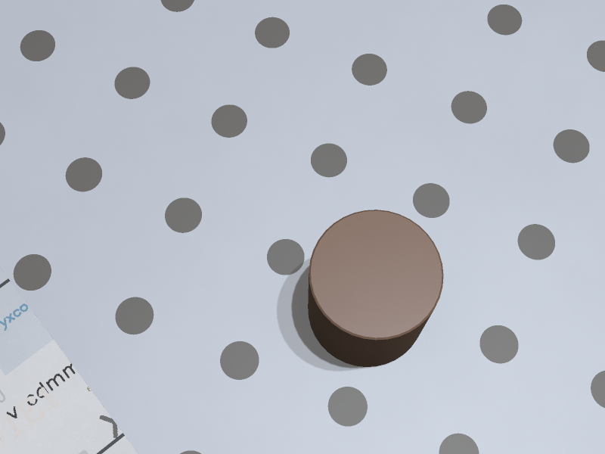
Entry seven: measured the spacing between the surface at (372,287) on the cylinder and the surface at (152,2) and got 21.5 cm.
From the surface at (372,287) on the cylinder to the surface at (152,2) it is 21.5 cm.
